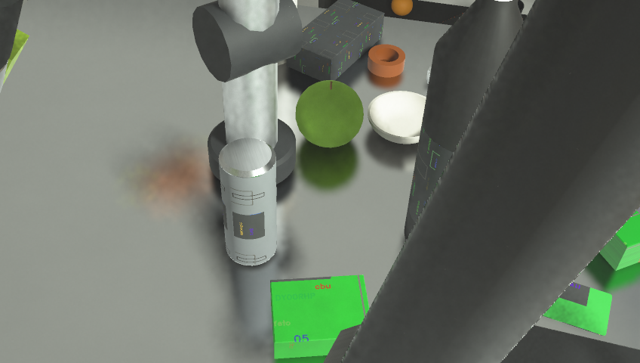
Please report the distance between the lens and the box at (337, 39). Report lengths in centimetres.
99.7 cm
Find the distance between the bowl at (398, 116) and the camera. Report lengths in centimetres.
94.7 cm
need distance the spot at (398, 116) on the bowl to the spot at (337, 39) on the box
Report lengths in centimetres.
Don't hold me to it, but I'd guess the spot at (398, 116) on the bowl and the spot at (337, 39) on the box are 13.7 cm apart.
13.8 cm
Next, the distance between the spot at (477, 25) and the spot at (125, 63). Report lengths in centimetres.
55.9 cm
